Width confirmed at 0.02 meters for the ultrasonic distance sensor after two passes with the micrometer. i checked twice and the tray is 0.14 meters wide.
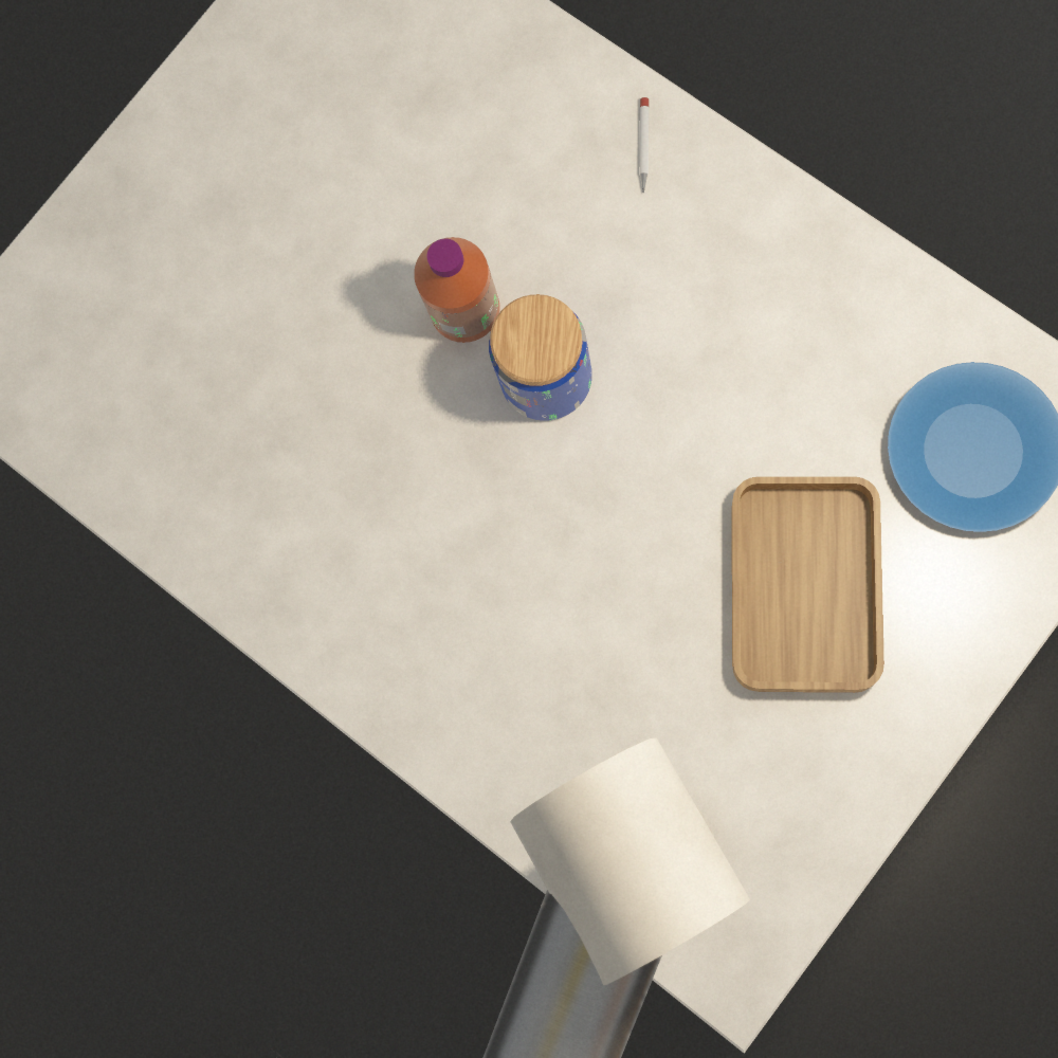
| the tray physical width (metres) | 0.14 |
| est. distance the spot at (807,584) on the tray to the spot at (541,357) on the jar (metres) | 0.34 |
